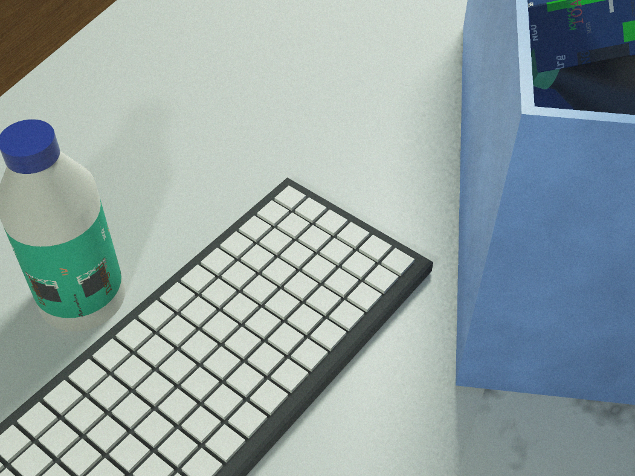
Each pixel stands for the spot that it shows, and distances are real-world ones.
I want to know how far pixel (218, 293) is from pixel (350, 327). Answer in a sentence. The distance from pixel (218, 293) to pixel (350, 327) is 9 centimeters.
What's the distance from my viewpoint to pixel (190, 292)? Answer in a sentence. In camera coordinates, pixel (190, 292) has a depth of 54.5 centimeters.
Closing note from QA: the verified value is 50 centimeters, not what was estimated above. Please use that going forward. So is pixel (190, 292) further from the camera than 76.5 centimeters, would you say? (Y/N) N
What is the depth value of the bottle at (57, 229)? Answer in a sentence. Seen from the camera, the bottle at (57, 229) lies at a depth of 43.5 centimeters.
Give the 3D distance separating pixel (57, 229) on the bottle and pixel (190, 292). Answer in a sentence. A straight line from pixel (57, 229) on the bottle to pixel (190, 292) would be 9.5 centimeters long.
